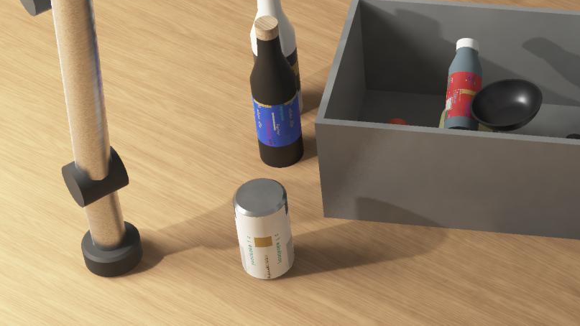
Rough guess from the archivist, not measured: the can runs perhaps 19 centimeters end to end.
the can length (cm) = 13
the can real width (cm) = 6
